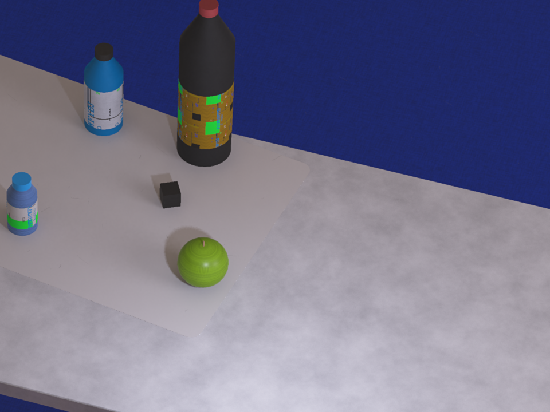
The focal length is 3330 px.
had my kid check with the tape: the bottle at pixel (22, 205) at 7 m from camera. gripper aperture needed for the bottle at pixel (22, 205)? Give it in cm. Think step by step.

Distance from the camera = 700.0 cm (from the question)
Edges: (7, 203), (37, 203)
Size in the image = 37 − 7 = 30 px
True size = distance from the camera × size in the image / focal length = 700.0 × 30 / 3330 = 6.3 cm
